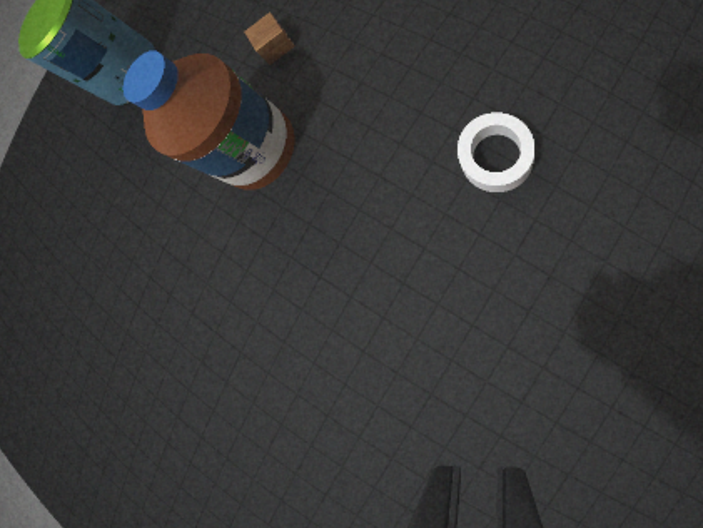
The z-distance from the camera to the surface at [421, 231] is 328 millimeters.
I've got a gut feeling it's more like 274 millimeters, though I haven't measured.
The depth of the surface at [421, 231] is 328 millimeters.
